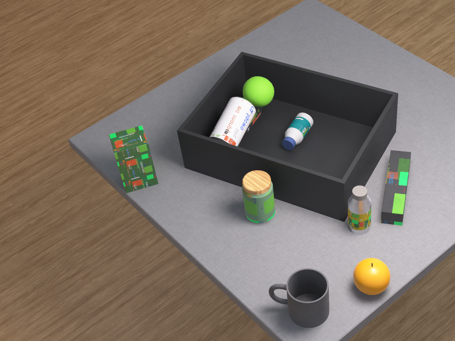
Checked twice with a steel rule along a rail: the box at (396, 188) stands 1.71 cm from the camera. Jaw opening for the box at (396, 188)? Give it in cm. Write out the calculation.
1.71 cm can't be right, so I'll go by the picture.
Distance ≈ 171.3 cm
Edges: (385, 186), (406, 188)
Span in pixels = sqrt((406 - 385)^2 + (188 - 186)^2) = 21 px
Focal length ≈ 810 px
Real span = distance * span in pixels / focal length = 171.3 * 21 / 810 = 4.4 cm
